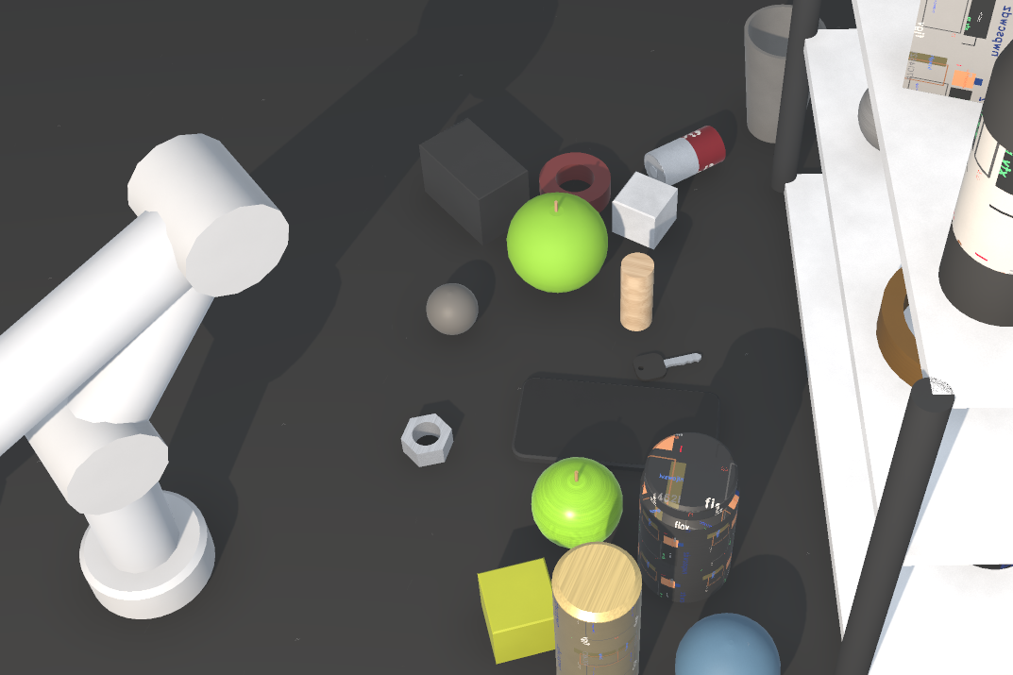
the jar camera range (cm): 92
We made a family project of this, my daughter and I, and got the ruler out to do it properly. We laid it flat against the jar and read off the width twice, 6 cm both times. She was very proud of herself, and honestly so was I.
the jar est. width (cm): 6
